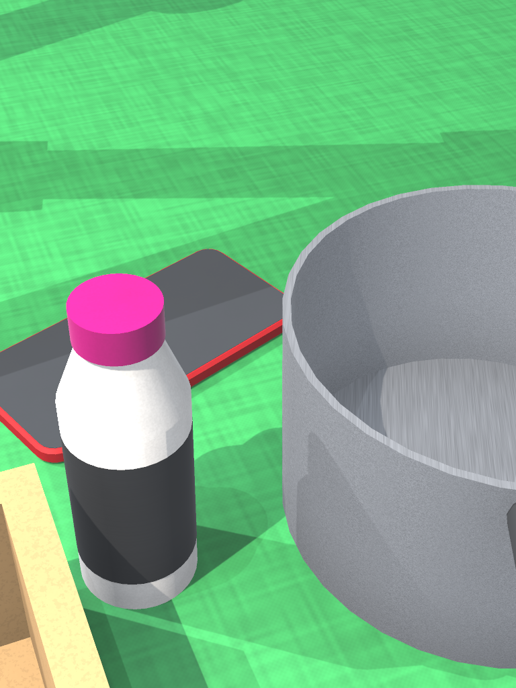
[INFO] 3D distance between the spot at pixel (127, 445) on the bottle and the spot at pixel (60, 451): 11.5 centimetres.
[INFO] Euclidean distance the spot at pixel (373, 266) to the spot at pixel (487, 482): 15.2 centimetres.
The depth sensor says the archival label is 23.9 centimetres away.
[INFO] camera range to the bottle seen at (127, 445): 33.8 centimetres.
